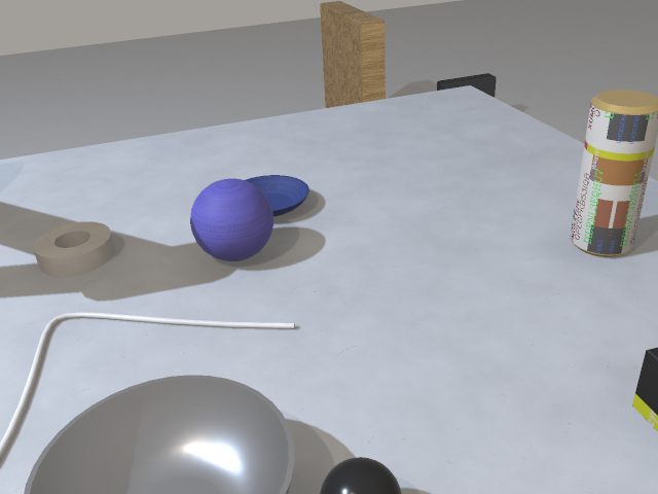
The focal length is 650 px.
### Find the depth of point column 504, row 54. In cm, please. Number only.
376.7

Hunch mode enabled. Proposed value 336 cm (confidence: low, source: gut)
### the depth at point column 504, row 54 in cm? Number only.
376.7

